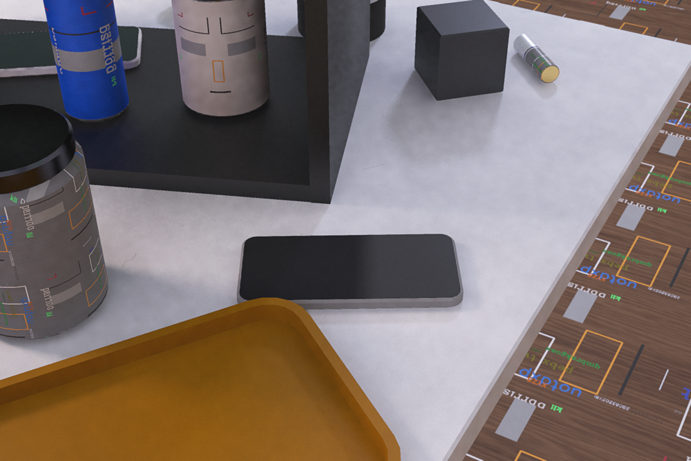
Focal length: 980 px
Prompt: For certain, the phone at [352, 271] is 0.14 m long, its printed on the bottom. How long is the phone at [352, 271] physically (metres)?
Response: 0.14 m.

